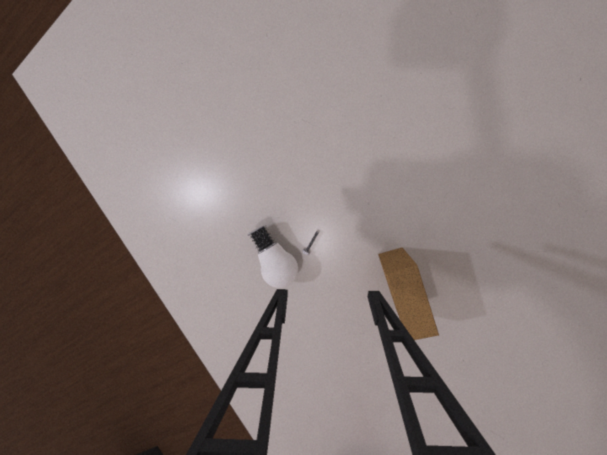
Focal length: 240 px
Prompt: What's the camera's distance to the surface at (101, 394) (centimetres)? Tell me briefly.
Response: About 137.5 centimetres.

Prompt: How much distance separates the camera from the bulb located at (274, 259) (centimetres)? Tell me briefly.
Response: It's roughly 26.2 centimetres from the lens.

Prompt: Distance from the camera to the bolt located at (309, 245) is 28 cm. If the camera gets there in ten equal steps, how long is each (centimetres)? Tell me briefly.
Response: That comes to 2.8 centimetres.

